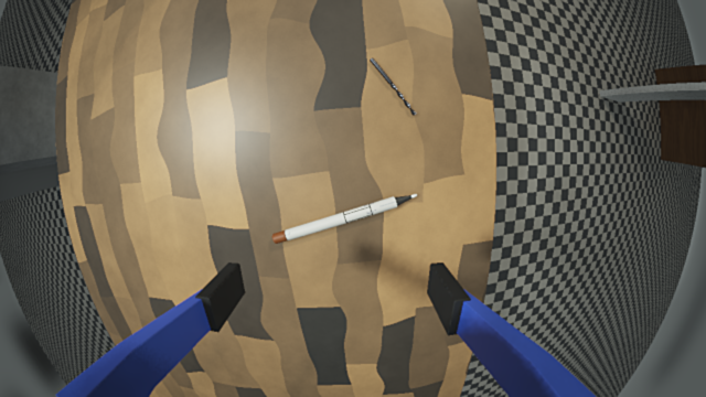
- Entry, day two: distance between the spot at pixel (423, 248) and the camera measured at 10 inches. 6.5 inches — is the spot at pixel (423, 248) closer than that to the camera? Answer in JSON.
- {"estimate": false}
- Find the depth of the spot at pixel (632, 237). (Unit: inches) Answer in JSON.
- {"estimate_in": 42.8}
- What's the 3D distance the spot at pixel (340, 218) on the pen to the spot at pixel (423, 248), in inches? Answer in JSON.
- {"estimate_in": 3.6}
